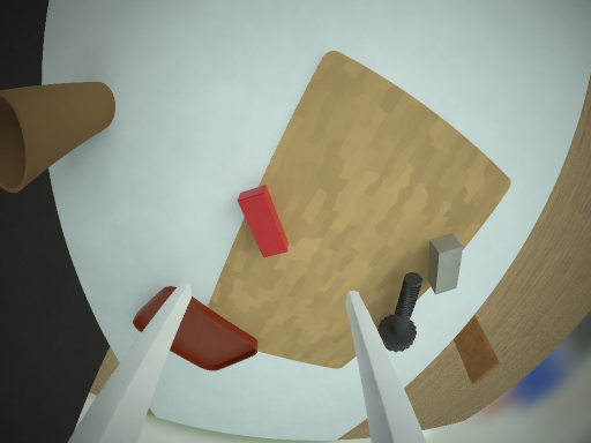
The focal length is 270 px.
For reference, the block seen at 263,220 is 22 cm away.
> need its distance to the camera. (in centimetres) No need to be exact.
22 cm, going by the figure you gave.
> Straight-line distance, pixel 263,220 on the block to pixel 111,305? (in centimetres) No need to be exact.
I get 28 cm.
